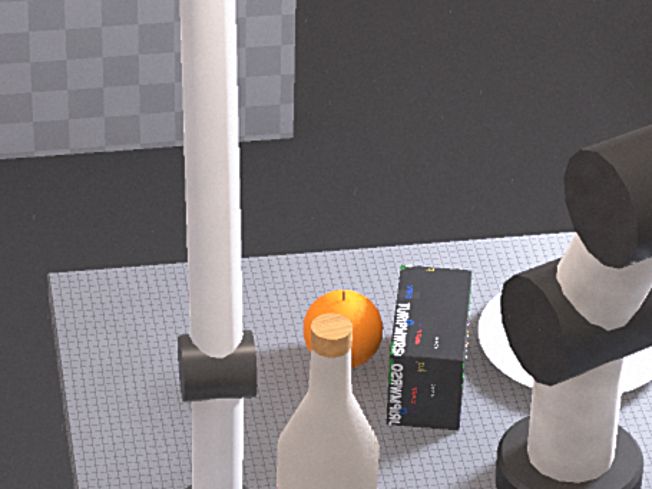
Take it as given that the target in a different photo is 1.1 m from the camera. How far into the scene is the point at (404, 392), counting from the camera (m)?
2.45 m

